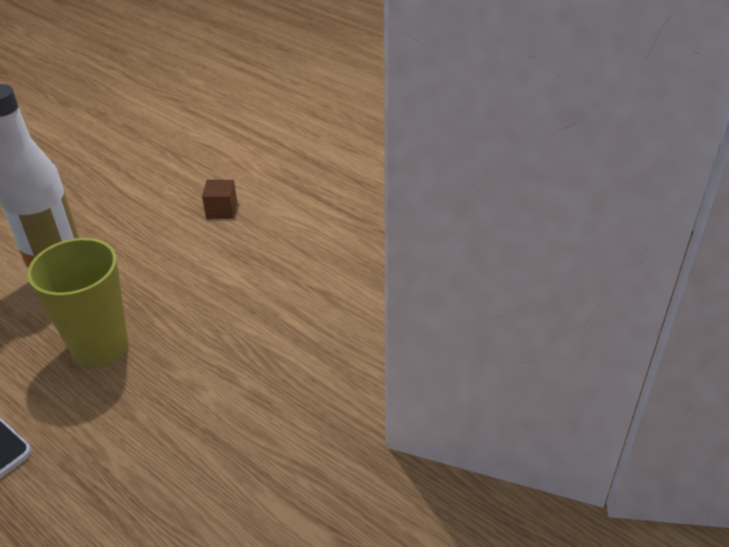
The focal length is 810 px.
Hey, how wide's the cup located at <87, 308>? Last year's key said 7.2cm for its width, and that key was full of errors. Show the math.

Depth: about 74.4 cm
Edges: (52, 320), (119, 282)
Span in pixels = sqrt((119 - 52)^2 + (320 - 282)^2) = 77 px
Real span = depth * span in pixels / focal length = 74.4 * 77 / 810 = 7.1 cm
